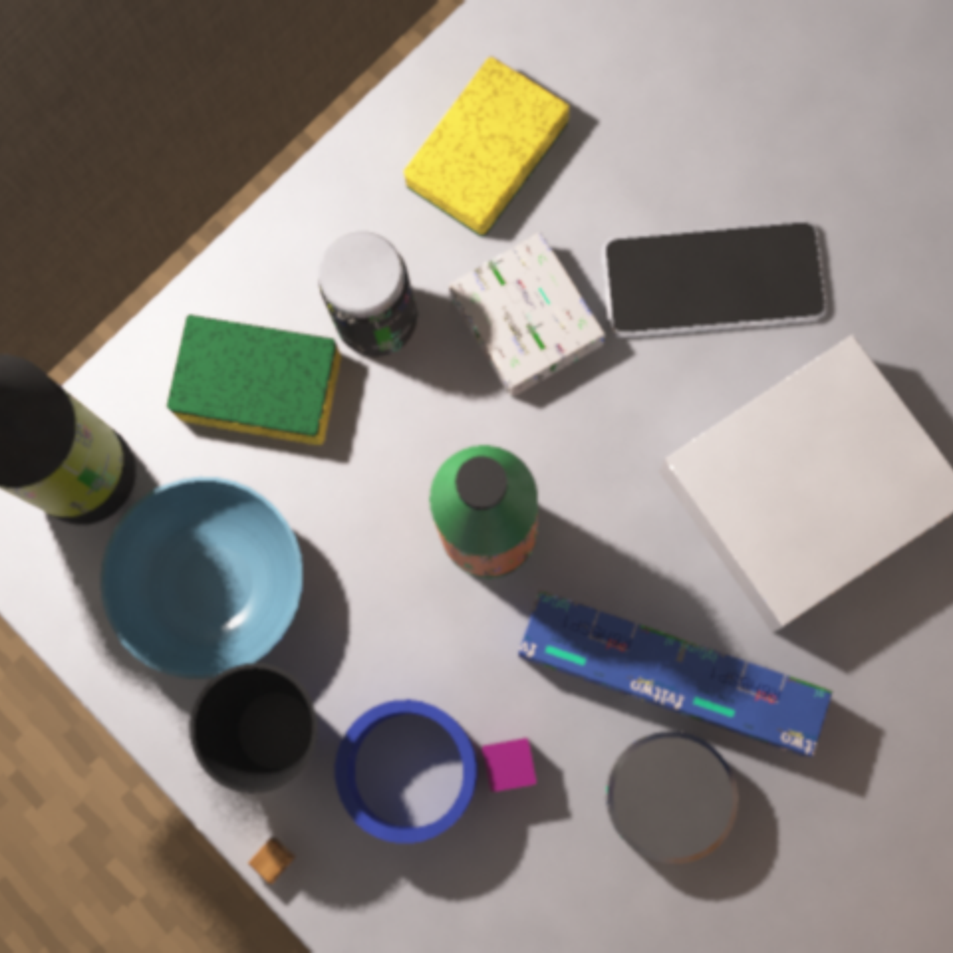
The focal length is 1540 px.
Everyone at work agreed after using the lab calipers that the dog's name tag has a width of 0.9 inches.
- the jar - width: 2.4 inches
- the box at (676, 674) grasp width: 1.8 inches
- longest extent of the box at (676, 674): 7.9 inches
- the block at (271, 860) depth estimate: 40.4 inches
